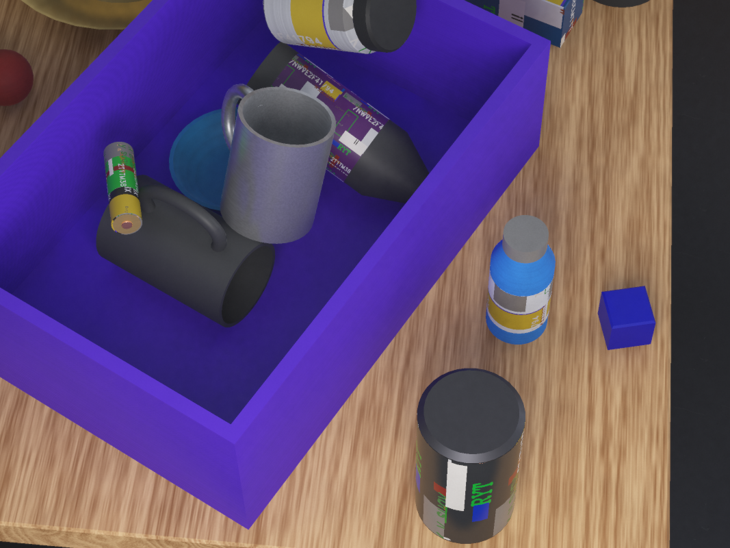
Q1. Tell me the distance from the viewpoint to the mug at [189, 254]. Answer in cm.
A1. 117.9 centimetres

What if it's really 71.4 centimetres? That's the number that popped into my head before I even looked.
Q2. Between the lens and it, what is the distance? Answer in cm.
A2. 117.9 centimetres

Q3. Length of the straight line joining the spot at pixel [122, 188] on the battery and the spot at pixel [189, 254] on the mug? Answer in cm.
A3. 6.4 centimetres

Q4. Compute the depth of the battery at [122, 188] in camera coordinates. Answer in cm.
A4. 116.8 centimetres

